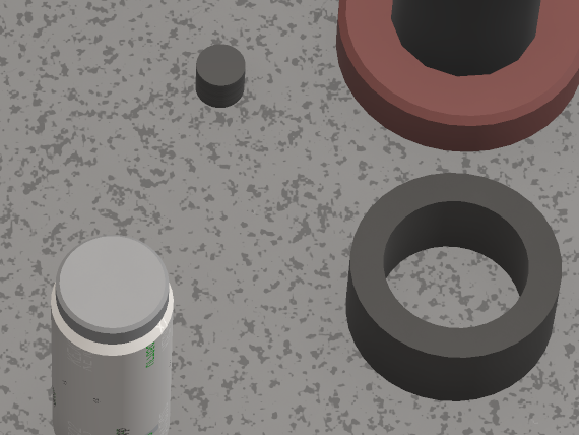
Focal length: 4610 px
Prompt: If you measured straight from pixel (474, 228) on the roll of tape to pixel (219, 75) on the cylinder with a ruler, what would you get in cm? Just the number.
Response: 16

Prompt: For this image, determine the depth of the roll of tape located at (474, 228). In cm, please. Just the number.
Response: 244

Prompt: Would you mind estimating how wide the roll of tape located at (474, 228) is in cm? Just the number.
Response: 11

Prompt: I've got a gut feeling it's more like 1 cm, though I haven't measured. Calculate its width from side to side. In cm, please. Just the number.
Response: 11

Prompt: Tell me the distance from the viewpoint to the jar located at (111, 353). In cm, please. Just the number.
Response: 227

